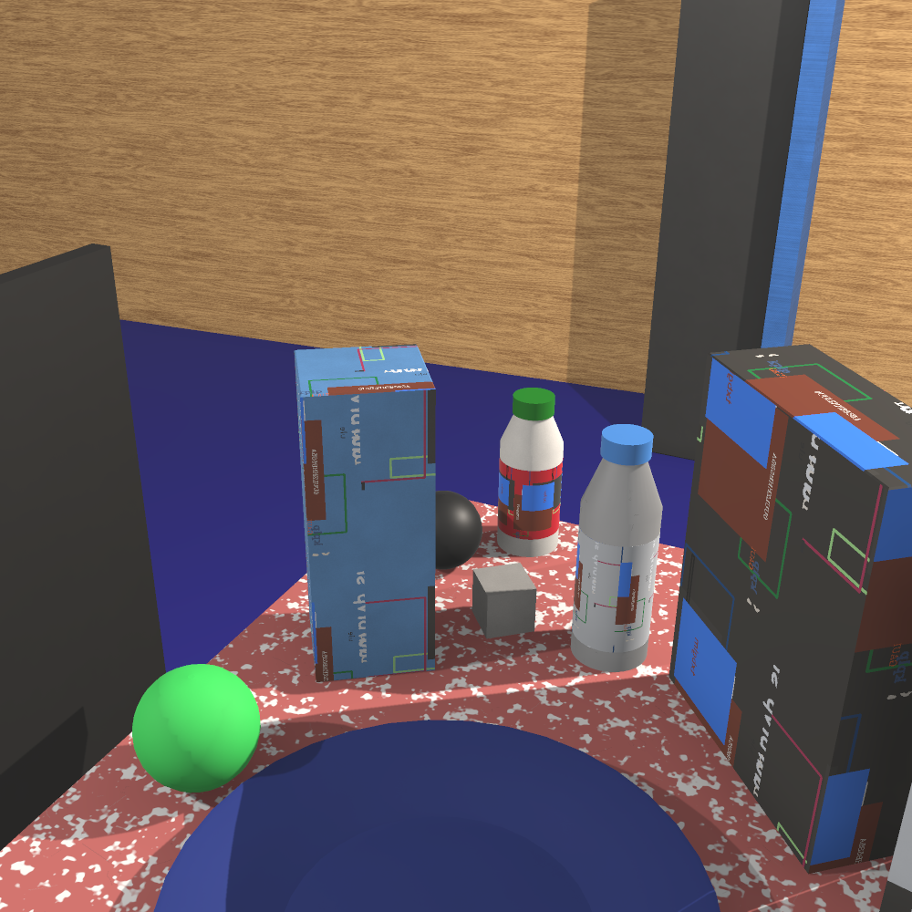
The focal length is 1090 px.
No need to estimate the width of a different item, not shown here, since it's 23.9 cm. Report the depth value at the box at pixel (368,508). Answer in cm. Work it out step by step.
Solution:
Actual span ≈ 7.5 cm
Opposite edges: (304, 516), (434, 508)
Span in pixels = √((434 − 304)² + (516 − 508)²) = 130 px
Distance from the camera = focal length × actual span / span in pixels = 1090 × 7.5 / 130 = 62.9 cm
